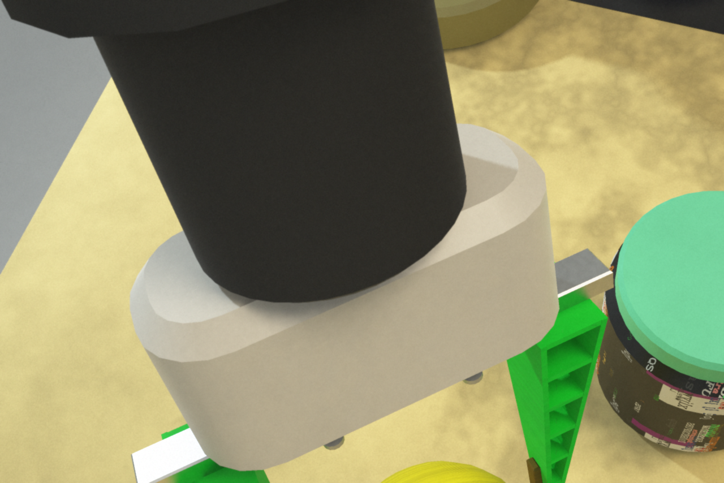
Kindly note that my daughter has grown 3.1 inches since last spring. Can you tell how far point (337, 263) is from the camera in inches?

5.6 inches

